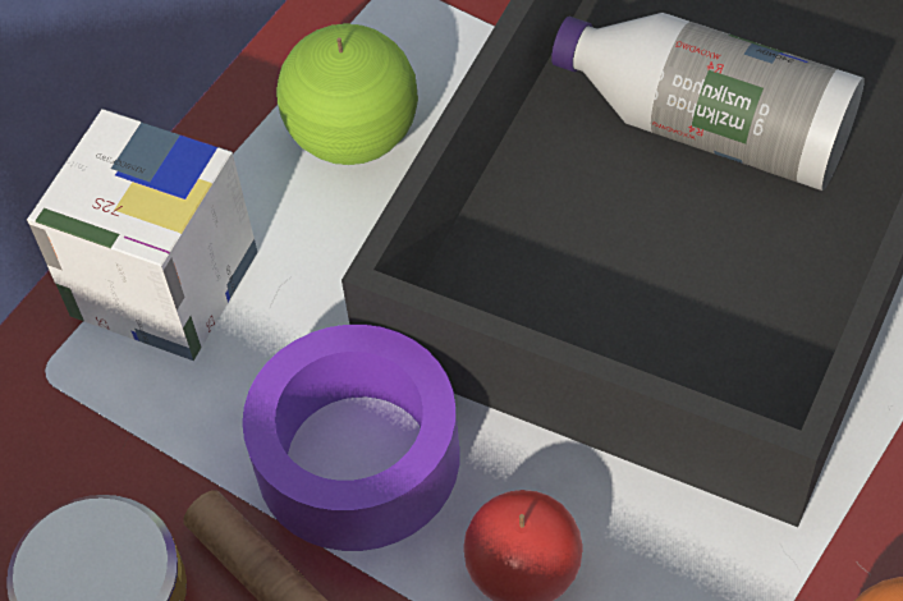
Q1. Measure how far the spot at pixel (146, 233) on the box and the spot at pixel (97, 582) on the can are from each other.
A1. Approximately 7.1 inches

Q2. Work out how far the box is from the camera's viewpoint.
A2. Approximately 35.5 inches

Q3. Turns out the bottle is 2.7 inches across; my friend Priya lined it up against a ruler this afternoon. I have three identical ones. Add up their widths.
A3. 8.1 inches

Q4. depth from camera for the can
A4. Approximately 35.5 inches

